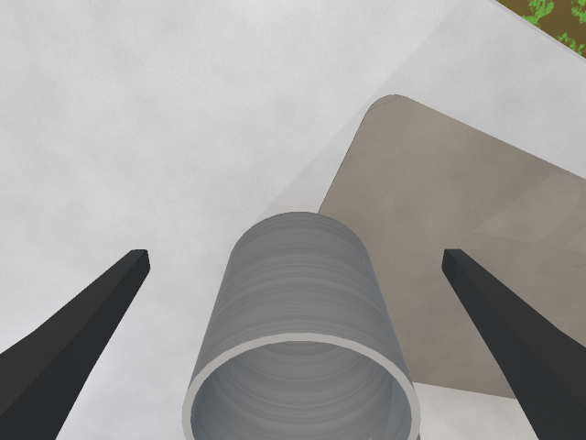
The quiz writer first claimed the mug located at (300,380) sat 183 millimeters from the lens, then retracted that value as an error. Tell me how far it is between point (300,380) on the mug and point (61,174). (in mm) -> My estimate is 159 millimeters.
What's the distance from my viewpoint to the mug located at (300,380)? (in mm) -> Roughly 200 millimeters.
